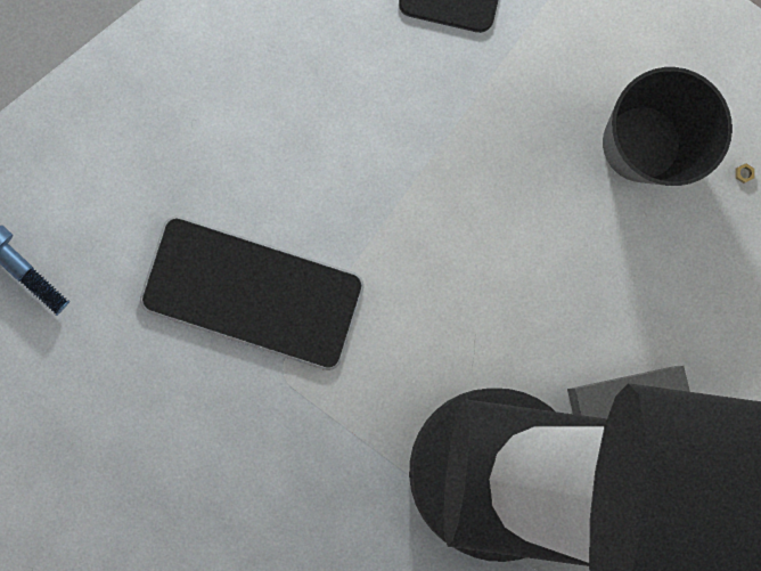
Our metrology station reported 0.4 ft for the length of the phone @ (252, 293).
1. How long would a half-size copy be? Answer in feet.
0.2
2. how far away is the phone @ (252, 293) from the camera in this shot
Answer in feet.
3.6
